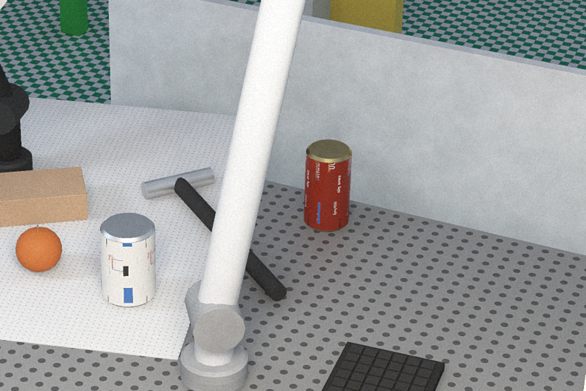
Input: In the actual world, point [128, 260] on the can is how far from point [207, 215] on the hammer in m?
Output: 0.24 metres
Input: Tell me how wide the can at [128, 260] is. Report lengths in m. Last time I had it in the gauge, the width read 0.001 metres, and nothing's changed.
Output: Roughly 0.07 metres. The 0.001 metres figure must have the wrong number or unit.
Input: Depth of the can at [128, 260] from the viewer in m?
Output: 2.31 metres
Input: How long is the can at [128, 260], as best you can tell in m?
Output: 0.13 metres
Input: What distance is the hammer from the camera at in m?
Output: 2.52 metres
